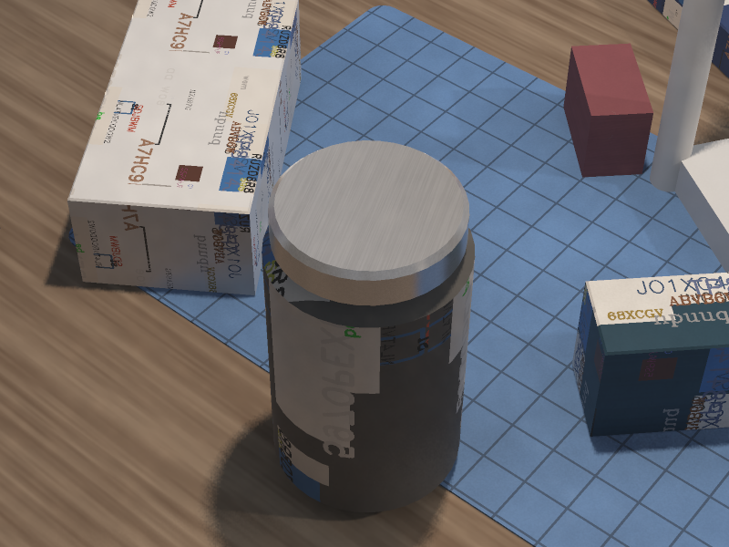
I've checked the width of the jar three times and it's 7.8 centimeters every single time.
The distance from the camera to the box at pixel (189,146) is 70.6 centimeters.
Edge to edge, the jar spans 7.8 centimeters.
